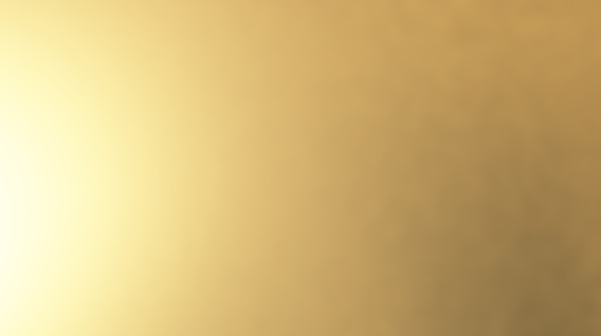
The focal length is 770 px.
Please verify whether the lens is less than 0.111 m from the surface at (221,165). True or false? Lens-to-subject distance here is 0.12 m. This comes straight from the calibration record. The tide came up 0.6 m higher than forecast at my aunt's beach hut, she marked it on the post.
false
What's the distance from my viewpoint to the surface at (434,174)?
~0.113 m
